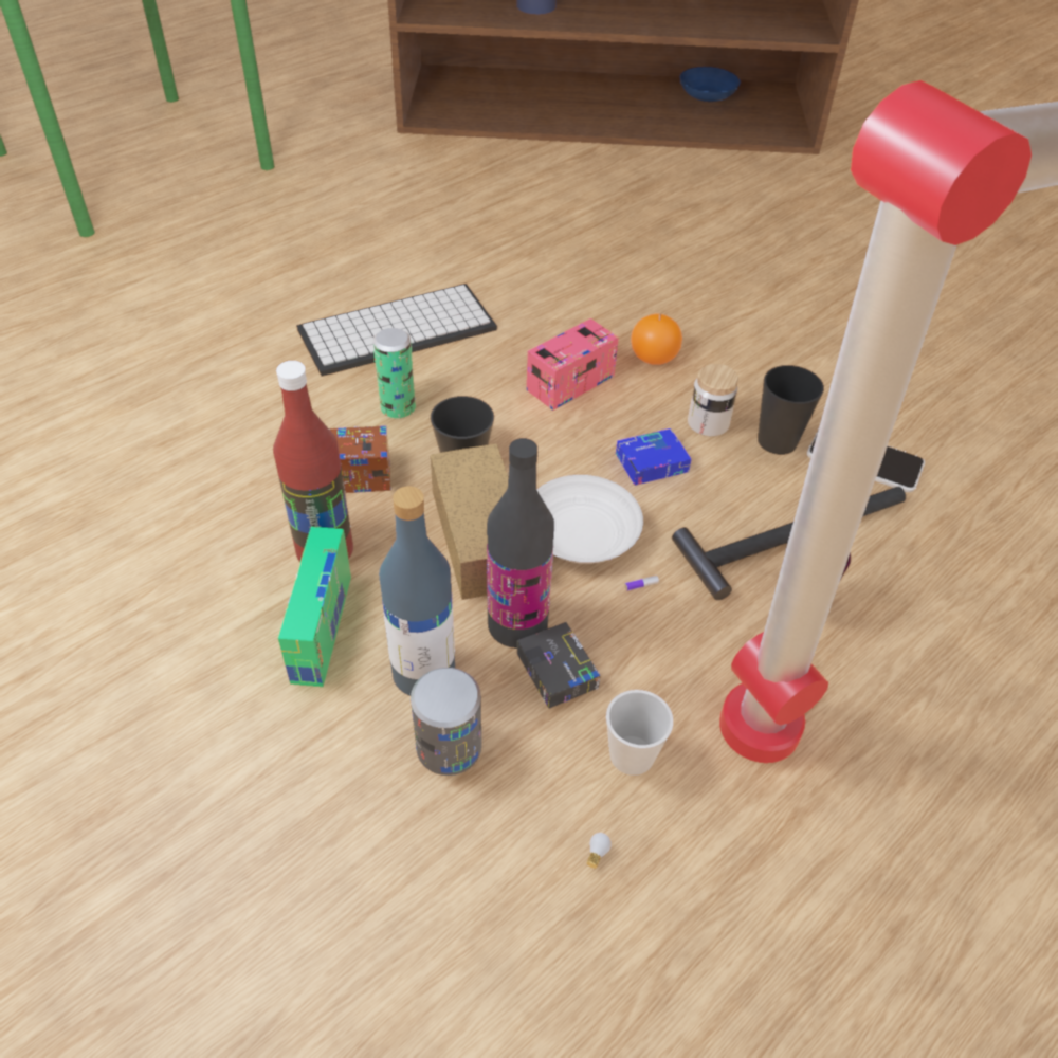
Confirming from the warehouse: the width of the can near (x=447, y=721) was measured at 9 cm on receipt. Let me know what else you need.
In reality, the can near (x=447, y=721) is 9 cm wide.
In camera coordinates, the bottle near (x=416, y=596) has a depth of 131.3 cm.
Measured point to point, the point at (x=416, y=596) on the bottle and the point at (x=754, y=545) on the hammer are 64.4 cm apart.
